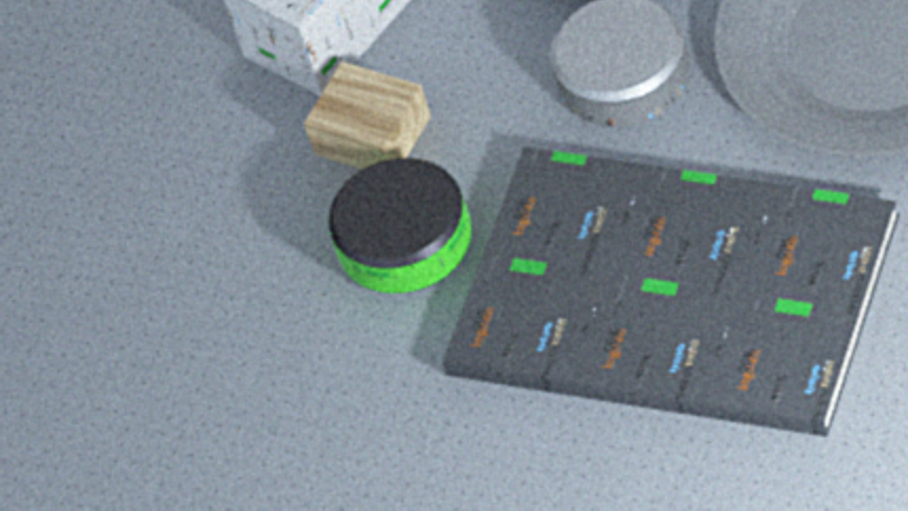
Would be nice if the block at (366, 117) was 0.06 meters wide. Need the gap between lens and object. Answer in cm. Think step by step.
Real size ≈ 6.6 cm
Edges: (316, 104), (417, 134)
Size in the image = √((417 - 316)² + (134 - 104)²) = 105 px
Focal length ≈ 5150 px
Depth = focal length × real size / size in the image = 5150 × 6.6 / 105 = 323.7 cm
